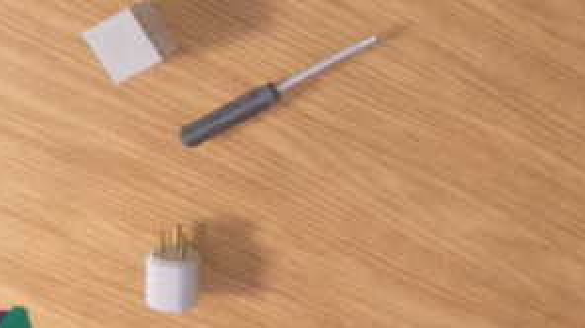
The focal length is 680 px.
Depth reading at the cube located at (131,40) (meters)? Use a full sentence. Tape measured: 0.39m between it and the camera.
The camera sees the cube located at (131,40) at a depth of 0.39m.
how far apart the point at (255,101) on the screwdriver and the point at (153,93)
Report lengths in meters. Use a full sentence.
The point at (255,101) on the screwdriver and the point at (153,93) are 0.065m apart.
